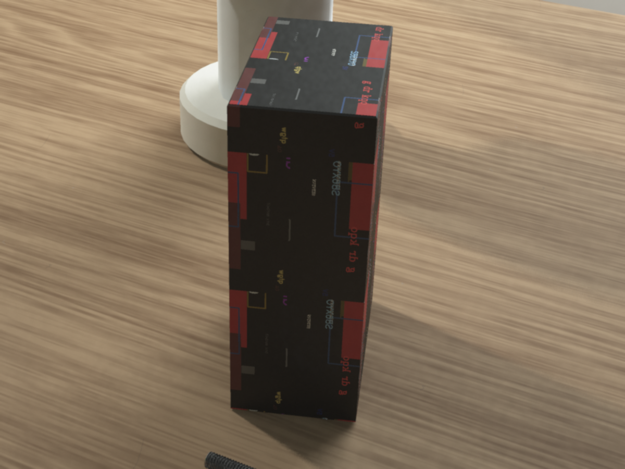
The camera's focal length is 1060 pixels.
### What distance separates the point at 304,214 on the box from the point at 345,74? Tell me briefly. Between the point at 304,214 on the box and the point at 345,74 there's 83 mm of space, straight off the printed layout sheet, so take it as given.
According to the information above, 83 mm.

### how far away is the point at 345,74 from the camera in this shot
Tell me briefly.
That's 600 mm.

